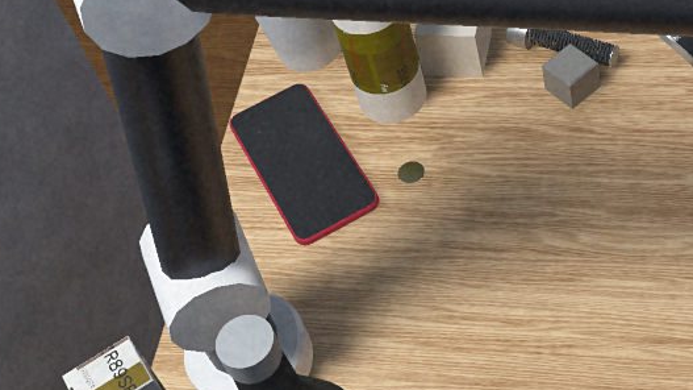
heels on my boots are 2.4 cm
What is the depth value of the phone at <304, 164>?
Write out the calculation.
True span ≈ 7.5 cm
Endpoints: (264, 185), (342, 140)
Span in the image = √((342 - 264)² + (185 - 140)²) = 90 px
Focal length ≈ 1280 px
Depth = focal length × true span / span in the image = 1280 × 7.5 / 90 = 106.7 cm
